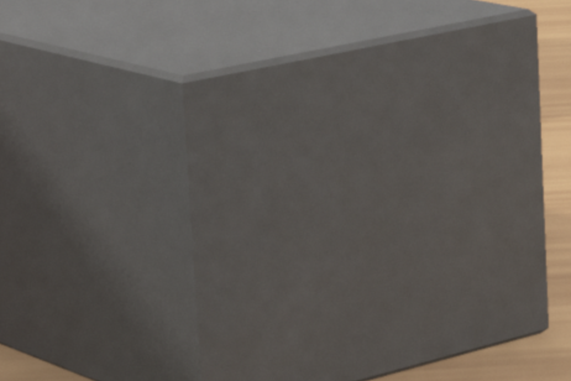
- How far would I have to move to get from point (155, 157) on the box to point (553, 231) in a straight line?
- About 0.108 metres apart.
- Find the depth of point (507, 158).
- Maybe 0.417 metres.
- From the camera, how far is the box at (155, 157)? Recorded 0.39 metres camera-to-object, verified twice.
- From what you told me, 0.39 metres.
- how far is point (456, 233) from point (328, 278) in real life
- 0.022 metres
